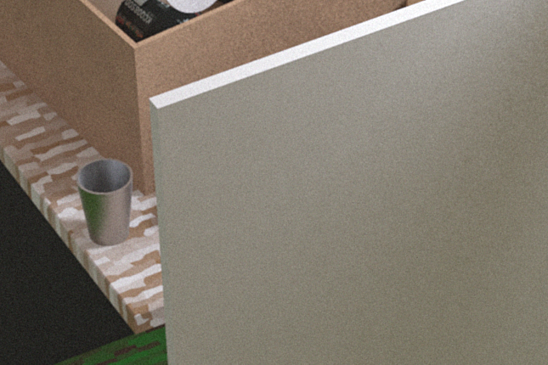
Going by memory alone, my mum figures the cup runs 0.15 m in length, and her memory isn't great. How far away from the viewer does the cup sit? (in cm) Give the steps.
Real size ≈ 10.1 cm
Edges: (104, 159), (104, 245)
Size in pixels = 245 - 159 = 86 px
Focal length ≈ 3640 px
Distance from the camera = focal length · real size / size in pixels = 3640 · 10.1 / 86 = 427.5 cm
